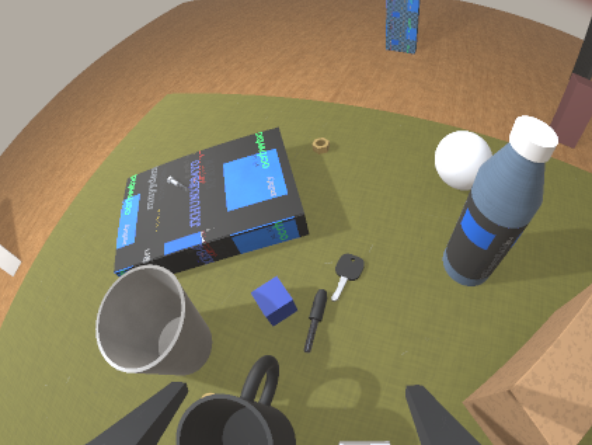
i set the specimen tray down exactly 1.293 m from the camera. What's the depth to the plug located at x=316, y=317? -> 0.264 m.
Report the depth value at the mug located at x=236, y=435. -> 0.22 m.
